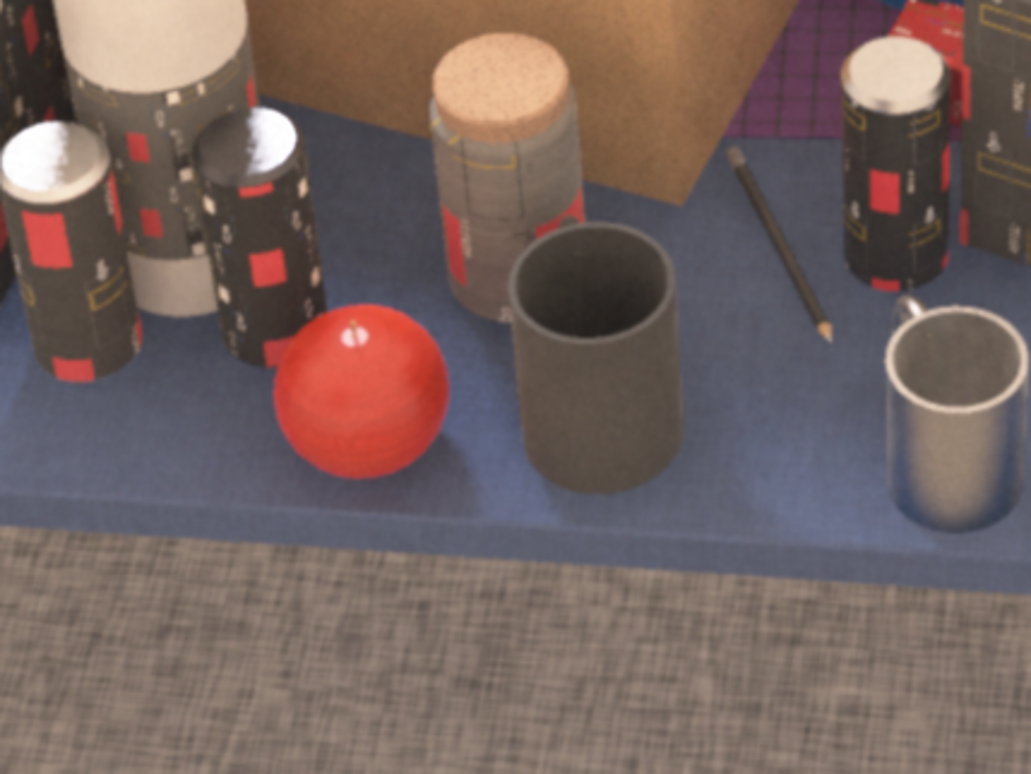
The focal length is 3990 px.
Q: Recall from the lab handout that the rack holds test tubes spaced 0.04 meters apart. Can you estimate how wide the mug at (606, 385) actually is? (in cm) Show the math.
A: Depth ≈ 187.2 cm
Edge pixels: (515, 358), (678, 349)
Span in the image = √((678 - 515)² + (358 - 349)²) = 163 px
True span = depth · span in the image / focal length = 187.2 · 163 / 3990 = 7.6 cm
